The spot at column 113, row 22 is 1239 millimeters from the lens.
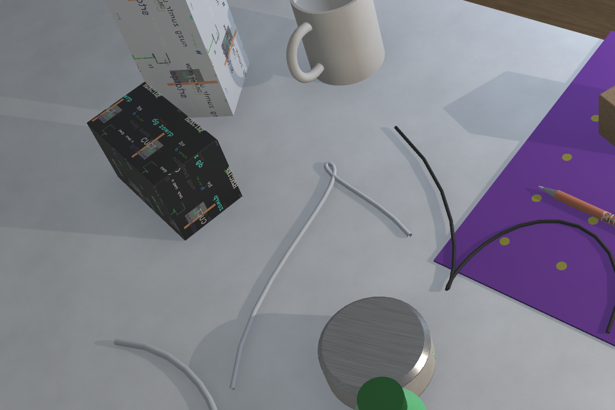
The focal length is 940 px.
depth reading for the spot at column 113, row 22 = 1239 millimeters
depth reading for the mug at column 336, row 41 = 1009 millimeters
